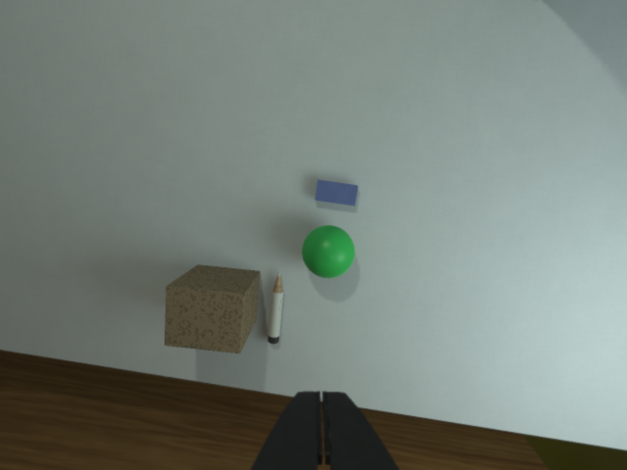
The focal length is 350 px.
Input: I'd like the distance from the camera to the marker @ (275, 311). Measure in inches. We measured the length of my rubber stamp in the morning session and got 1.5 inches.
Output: 18.4 inches
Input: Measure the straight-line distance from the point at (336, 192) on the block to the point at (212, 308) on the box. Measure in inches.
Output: 8.1 inches
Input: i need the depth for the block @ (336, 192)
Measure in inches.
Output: 17.4 inches
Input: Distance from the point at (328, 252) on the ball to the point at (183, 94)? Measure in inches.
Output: 10.8 inches
